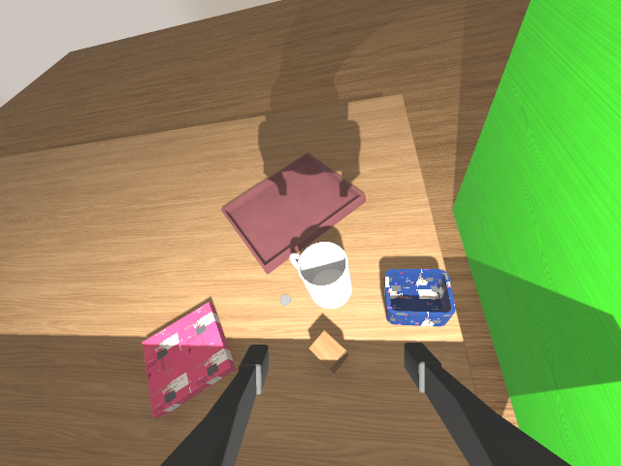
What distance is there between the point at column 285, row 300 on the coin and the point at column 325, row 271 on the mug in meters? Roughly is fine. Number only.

0.1

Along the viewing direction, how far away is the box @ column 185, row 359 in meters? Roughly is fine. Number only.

0.47

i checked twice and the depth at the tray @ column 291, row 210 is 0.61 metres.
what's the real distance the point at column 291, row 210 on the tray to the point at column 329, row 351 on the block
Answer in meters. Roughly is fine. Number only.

0.33

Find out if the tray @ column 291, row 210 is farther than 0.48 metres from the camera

Yes

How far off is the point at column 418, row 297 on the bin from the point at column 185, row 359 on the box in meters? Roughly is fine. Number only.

0.4

